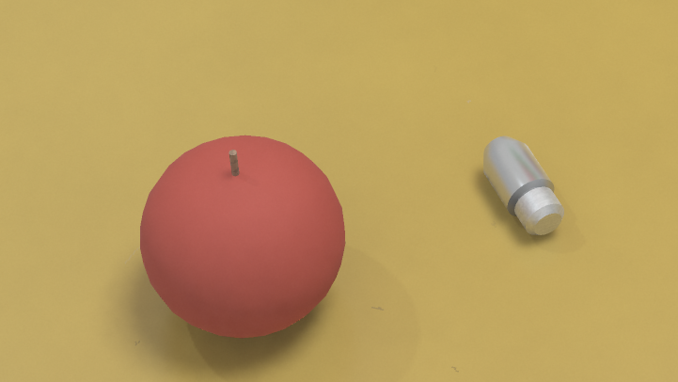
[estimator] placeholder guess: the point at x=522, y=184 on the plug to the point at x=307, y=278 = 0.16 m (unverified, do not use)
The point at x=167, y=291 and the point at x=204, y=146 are 0.05 m apart.
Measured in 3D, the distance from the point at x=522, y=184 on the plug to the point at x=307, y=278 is 0.1 m.
